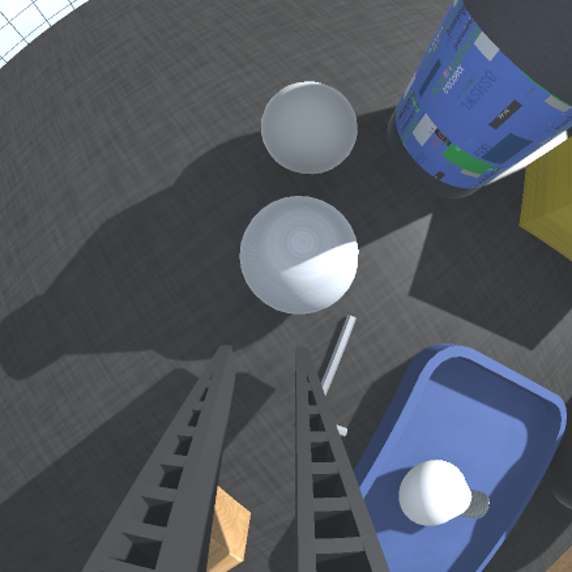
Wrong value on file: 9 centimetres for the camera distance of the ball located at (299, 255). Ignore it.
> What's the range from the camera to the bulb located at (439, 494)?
10 centimetres.
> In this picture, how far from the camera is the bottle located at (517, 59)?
6 centimetres.
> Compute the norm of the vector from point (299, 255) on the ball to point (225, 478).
11 centimetres.
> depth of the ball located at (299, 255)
10 centimetres.
